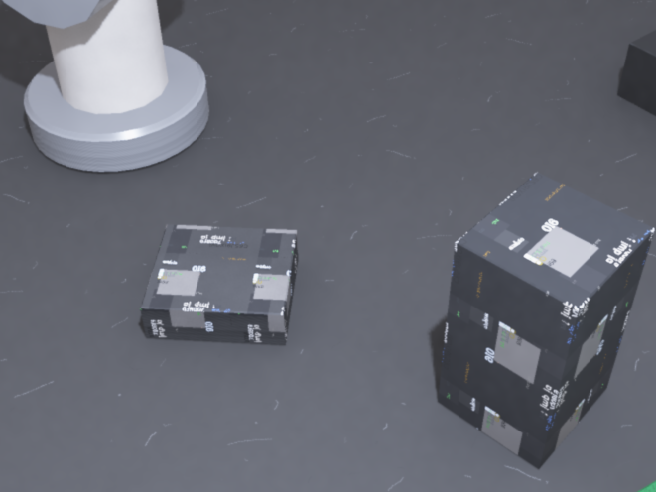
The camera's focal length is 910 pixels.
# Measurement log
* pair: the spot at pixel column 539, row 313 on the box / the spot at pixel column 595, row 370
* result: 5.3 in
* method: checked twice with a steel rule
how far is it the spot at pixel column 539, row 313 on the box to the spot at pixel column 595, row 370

5.3 in

